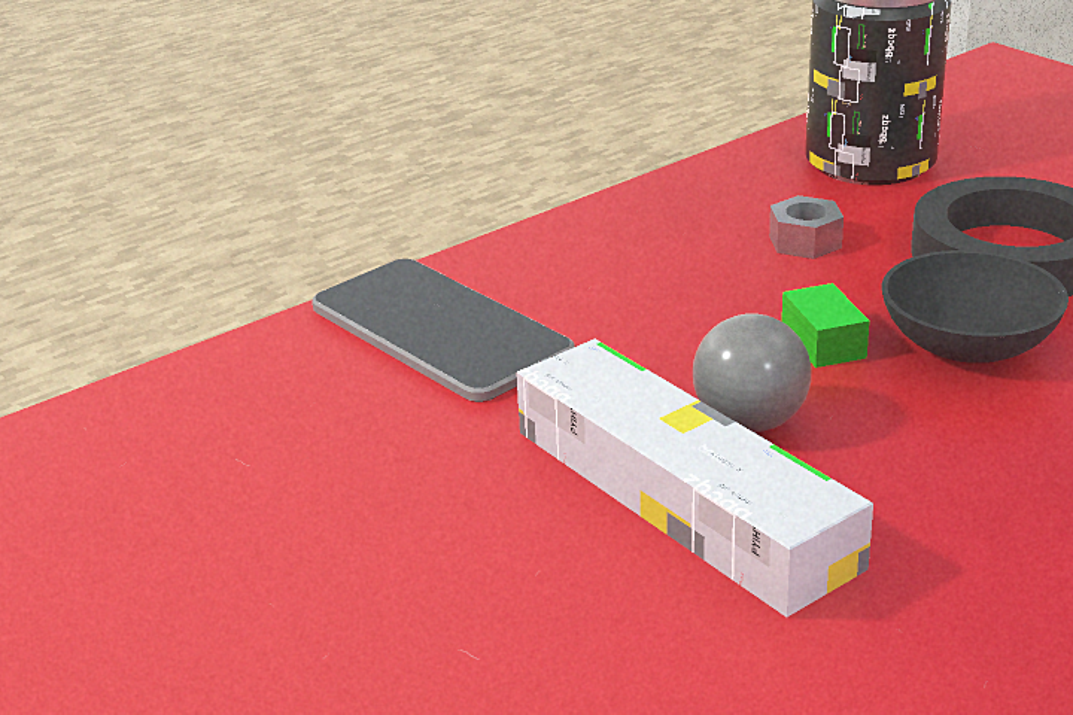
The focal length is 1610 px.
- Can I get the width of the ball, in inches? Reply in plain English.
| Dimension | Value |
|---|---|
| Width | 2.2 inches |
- According to the information above, 2.2 inches.
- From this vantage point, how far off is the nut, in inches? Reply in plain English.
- That's 37 inches.
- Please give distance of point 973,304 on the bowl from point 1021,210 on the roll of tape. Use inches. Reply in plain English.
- It comes to 4.7 inches.
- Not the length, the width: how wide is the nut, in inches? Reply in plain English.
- 1.7 inches wide.
